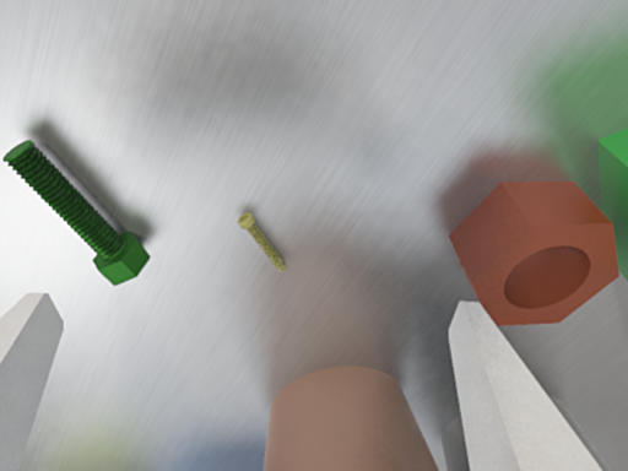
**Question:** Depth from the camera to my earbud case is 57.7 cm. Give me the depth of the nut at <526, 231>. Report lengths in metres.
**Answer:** 0.13

